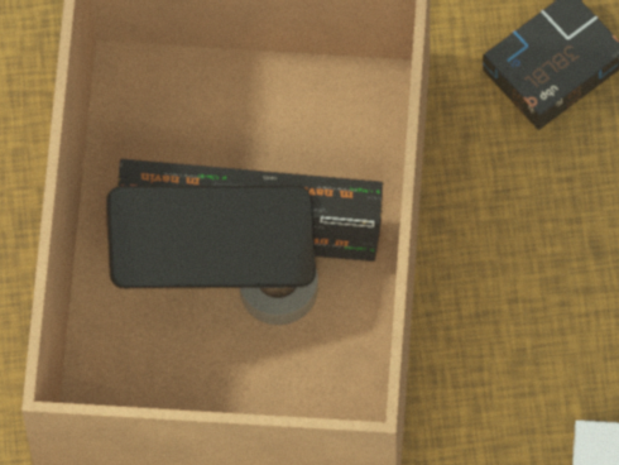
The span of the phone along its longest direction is 0.15 m.
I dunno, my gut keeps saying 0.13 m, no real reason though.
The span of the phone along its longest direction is 0.15 m.
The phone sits 3.4 m from the camera.
